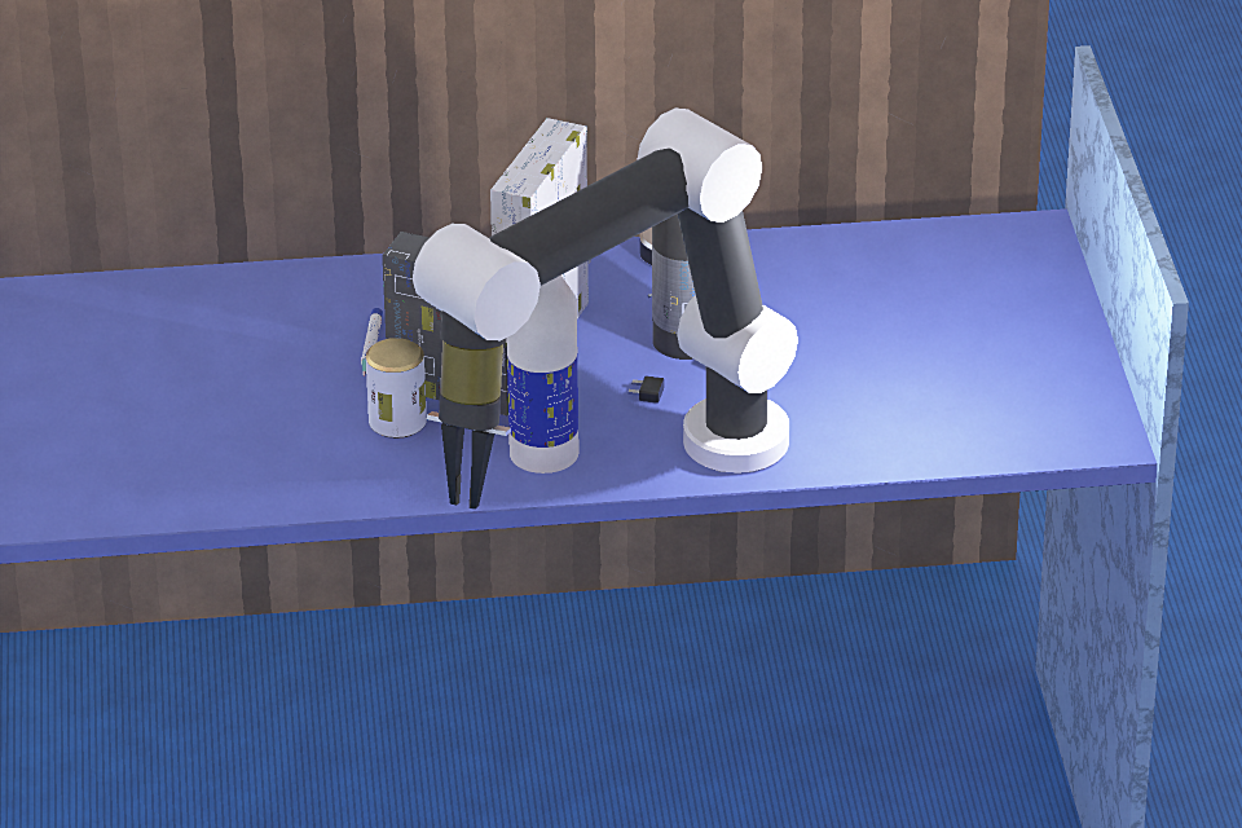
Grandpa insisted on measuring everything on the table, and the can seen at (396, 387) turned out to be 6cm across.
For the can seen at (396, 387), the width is 6cm.
